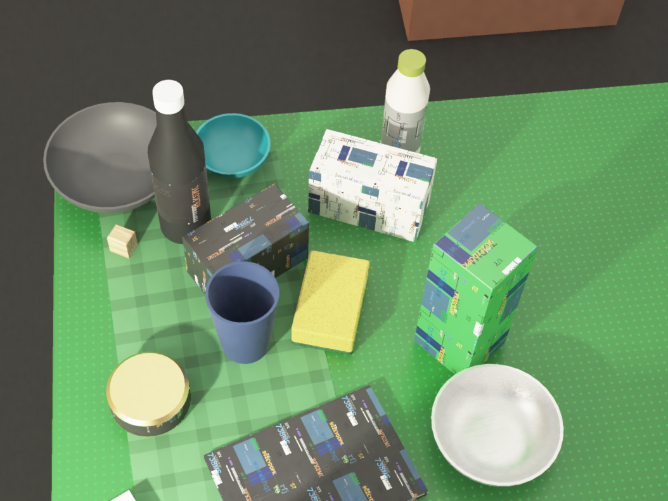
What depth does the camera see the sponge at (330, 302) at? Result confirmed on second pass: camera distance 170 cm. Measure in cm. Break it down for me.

Distance from the camera = 170.0 cm (given)
So the depth is 170.0 cm.
